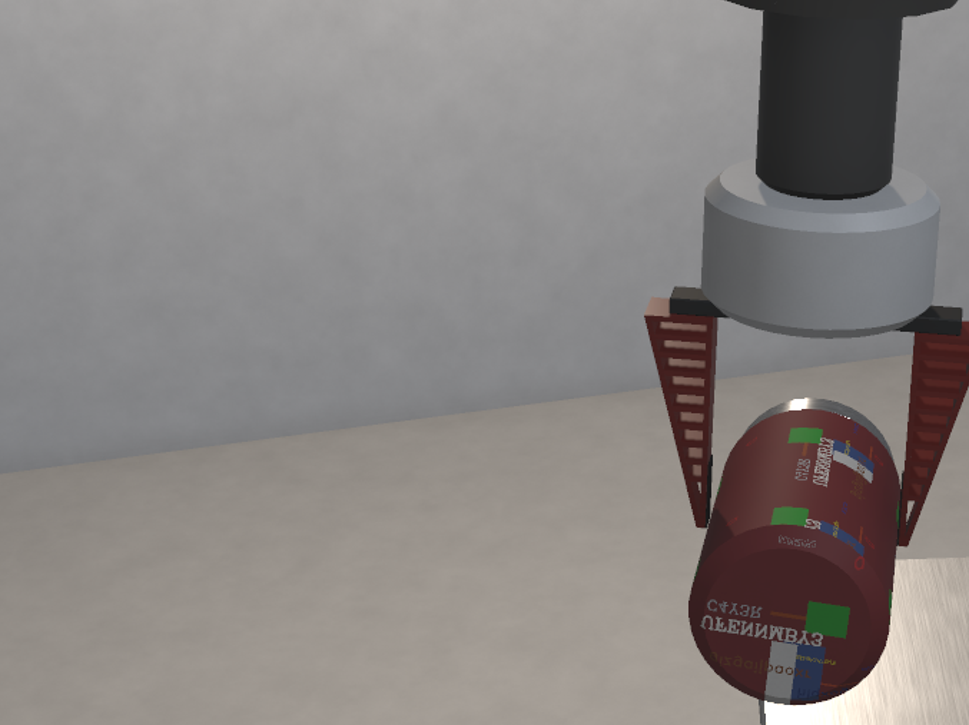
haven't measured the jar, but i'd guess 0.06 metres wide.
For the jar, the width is 0.066 metres.
